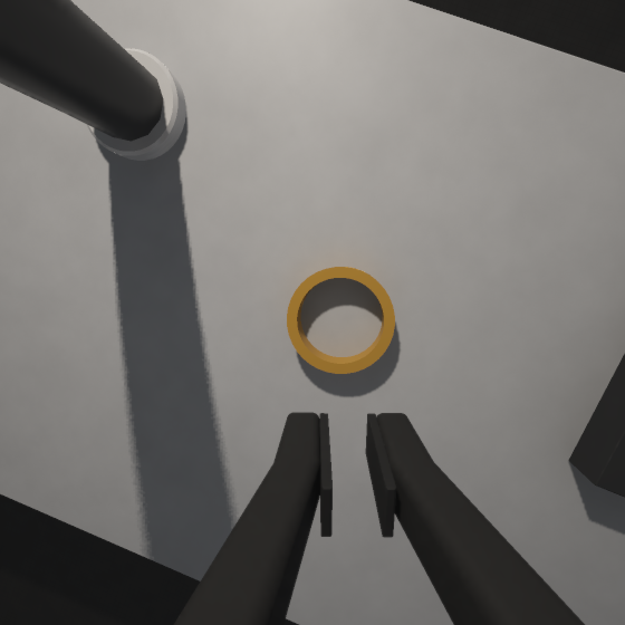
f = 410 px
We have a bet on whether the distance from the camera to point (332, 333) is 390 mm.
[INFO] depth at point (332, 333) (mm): 380
